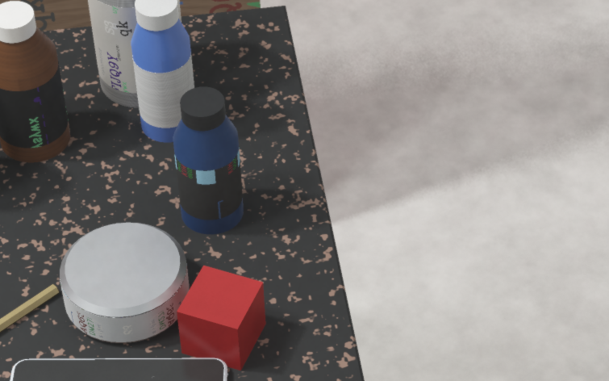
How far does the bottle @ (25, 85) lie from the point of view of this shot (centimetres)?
123.5 centimeters
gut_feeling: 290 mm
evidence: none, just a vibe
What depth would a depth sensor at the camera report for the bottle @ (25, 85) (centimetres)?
123.5 centimeters
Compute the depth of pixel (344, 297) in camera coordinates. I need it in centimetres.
119 centimeters
